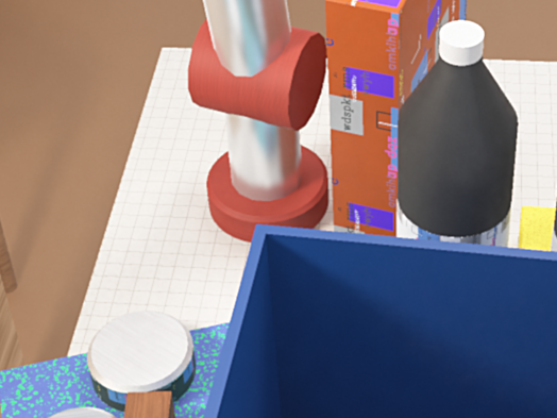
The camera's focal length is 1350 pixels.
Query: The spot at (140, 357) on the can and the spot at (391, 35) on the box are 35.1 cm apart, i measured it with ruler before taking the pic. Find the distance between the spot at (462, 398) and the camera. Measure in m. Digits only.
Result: 1.087
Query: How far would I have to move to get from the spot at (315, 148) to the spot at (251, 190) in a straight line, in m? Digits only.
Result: 0.137
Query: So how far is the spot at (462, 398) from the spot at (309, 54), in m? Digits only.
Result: 0.336
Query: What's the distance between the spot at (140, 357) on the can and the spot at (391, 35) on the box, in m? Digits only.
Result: 0.351
